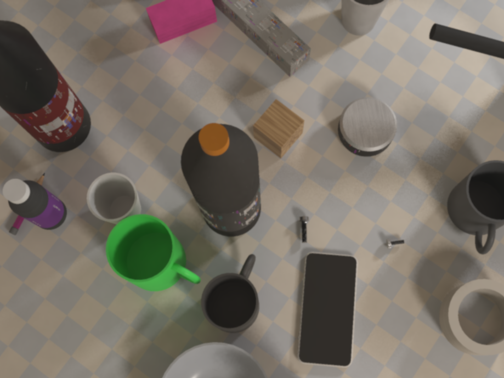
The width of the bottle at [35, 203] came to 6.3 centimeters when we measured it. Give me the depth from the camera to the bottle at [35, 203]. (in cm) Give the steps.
True size = 6.3 cm (given)
Edges: (25, 218), (43, 187)
Size in pixels = sqrt((43 - 25)^2 + (218 - 187)^2) = 36 px
Focal length: about 640 px
Distance from the camera = focal length * true size / size in pixels = 640 * 6.3 / 36 = 112.0 cm
